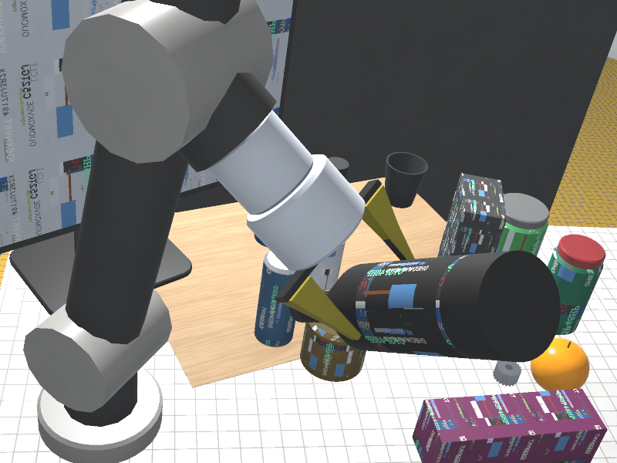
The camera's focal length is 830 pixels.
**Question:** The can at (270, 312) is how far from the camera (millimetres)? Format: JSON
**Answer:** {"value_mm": 1073}

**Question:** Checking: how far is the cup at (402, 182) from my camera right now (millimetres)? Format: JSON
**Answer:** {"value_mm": 1390}

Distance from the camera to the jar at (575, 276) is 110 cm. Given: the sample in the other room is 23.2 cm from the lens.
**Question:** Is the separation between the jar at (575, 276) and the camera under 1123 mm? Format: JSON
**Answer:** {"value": true}

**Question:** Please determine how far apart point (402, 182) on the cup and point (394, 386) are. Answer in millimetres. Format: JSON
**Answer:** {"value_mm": 405}

